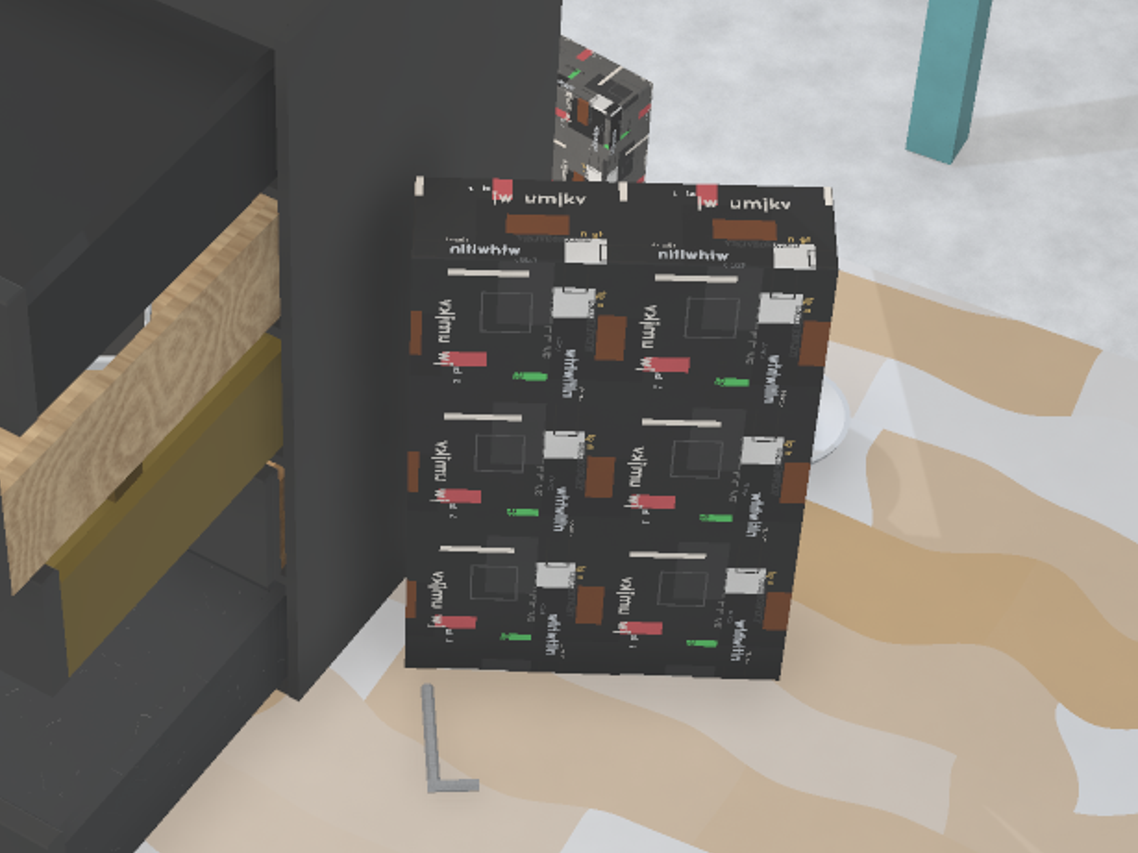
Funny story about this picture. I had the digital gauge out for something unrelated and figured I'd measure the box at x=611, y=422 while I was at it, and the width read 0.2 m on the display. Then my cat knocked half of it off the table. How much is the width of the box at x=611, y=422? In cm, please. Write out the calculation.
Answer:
Actual size = 20.0 cm (your figure)
Answer: 20.0 cm
